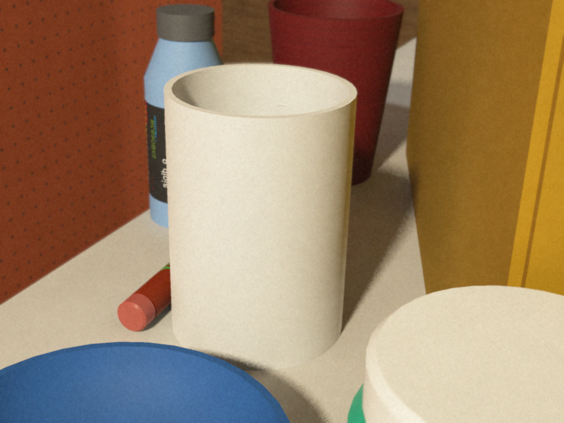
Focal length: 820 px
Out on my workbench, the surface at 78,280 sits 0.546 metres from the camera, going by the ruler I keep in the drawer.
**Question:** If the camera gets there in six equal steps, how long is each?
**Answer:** Going by the figure you gave, it's 0.091 metres.

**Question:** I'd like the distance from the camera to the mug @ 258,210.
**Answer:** The mug @ 258,210 is at a depth of 0.418 metres.

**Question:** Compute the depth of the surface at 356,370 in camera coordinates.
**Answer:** The surface at 356,370 has a depth from the camera of 0.462 metres.

